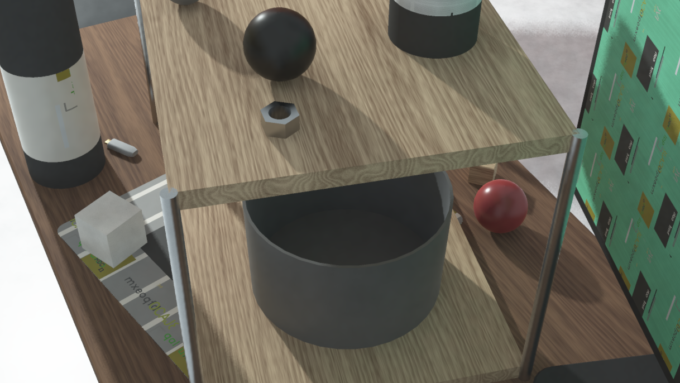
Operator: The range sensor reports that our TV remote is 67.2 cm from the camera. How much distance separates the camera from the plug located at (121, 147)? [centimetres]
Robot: 112.7 cm
